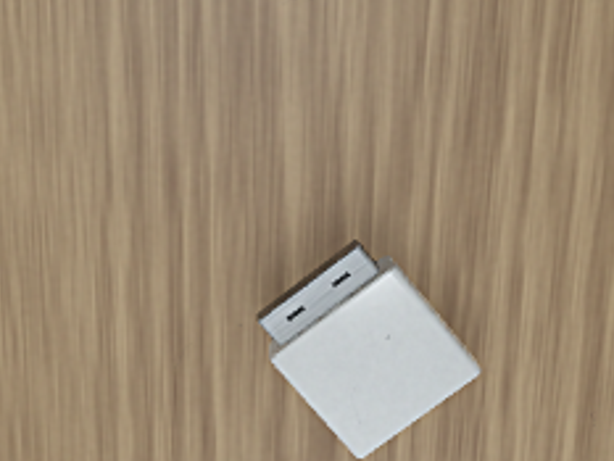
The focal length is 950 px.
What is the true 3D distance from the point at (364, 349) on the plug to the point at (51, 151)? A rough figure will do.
9 cm
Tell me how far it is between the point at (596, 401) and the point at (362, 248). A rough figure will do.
8 cm
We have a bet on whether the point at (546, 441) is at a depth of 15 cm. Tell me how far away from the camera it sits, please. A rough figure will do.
26 cm
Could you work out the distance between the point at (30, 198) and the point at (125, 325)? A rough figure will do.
4 cm
